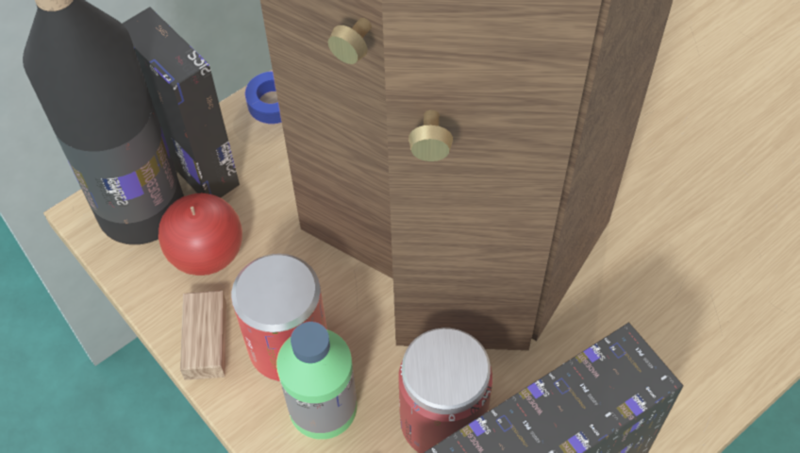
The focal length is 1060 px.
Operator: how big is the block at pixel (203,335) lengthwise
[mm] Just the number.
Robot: 80
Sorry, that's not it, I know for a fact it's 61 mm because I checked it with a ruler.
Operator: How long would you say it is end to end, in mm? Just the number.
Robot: 61
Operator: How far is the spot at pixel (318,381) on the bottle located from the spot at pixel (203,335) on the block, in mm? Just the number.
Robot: 124
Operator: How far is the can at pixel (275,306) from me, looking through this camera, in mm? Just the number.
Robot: 667
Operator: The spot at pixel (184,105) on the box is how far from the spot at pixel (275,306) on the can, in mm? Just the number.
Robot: 152
